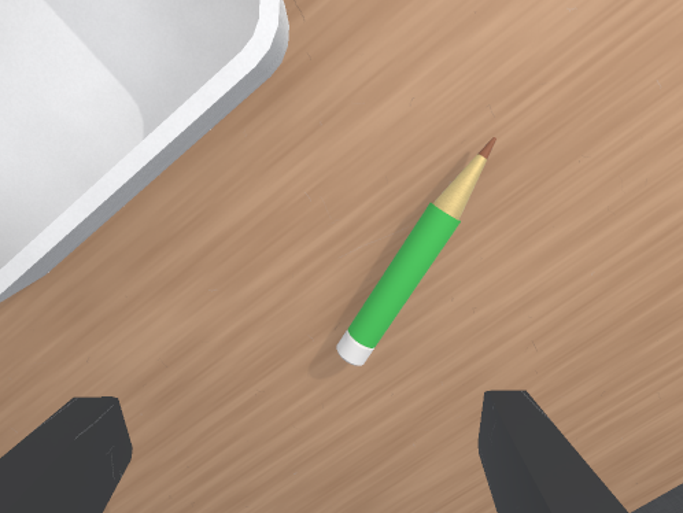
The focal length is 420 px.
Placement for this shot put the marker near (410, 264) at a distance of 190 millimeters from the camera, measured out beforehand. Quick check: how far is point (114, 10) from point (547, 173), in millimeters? 192 mm
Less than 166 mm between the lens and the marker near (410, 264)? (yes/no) no
